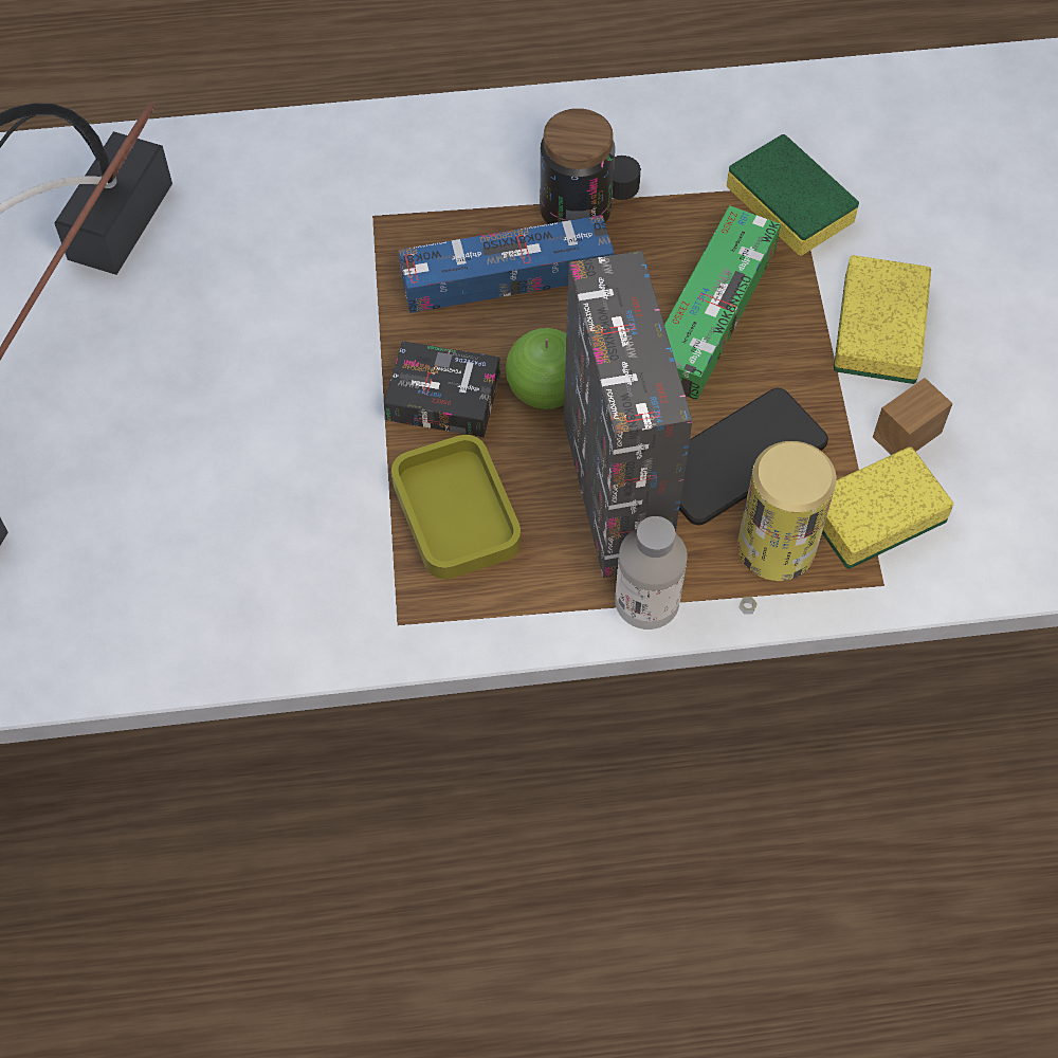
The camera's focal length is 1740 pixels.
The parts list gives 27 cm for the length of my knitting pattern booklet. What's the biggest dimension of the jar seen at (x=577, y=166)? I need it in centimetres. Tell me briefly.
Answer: The span of the jar seen at (x=577, y=166) along its longest direction is 10 centimeters.
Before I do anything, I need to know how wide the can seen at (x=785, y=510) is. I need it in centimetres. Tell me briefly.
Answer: The width of the can seen at (x=785, y=510) is 6 centimeters.
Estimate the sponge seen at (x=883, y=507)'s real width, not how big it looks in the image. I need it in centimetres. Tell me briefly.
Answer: In reality, the sponge seen at (x=883, y=507) is 7 centimeters wide.
